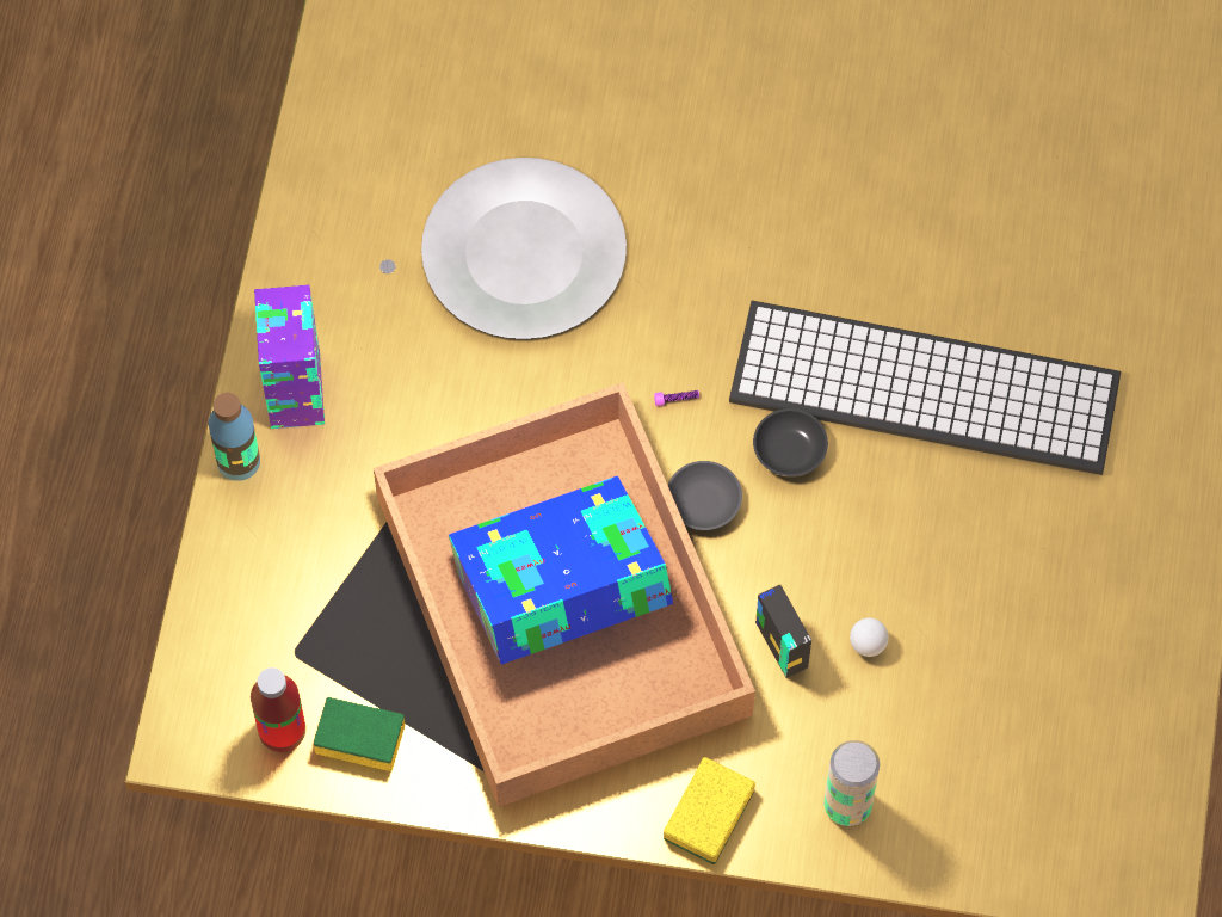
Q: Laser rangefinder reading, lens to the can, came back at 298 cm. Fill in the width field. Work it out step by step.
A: Distance from the camera ~ 298.0 cm, as given
Edges: (827, 779), (875, 787)
Apparent size = sqrt((875 - 827)**2 + (787 - 779)**2) = 49 px
Focal length ~ 3760 px
Actual size = distance from the camera * apparent size / focal length = 298.0 * 49 / 3760 = 3.9 cm
